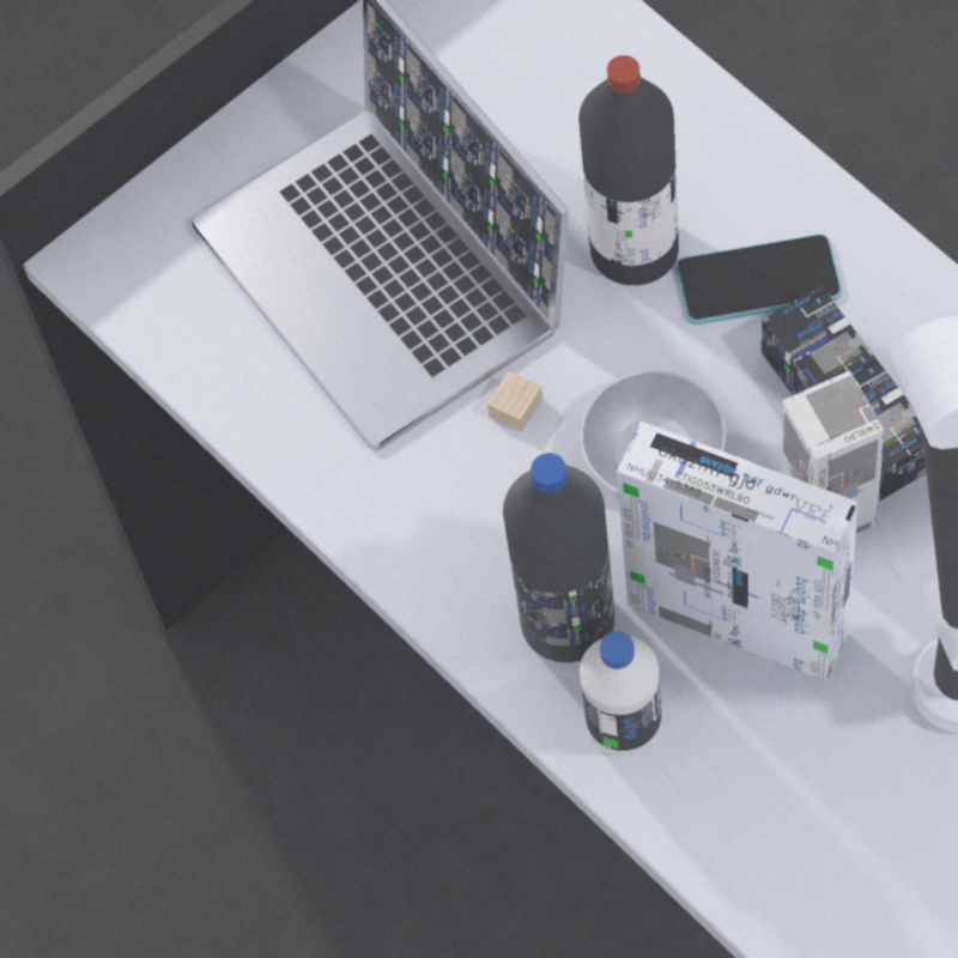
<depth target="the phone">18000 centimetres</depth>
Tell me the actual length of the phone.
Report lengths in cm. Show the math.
18000 centimetres can't be right, so I'll go by the picture.
Depth ≈ 301.2 cm
Edge pixels: (681, 292), (834, 265)
Span in pixels = √((834 - 681)² + (292 - 265)²) = 155 px
Focal length ≈ 3090 px
Real span = depth × span in pixels / focal length = 301.2 × 155 / 3090 = 15.1 cm
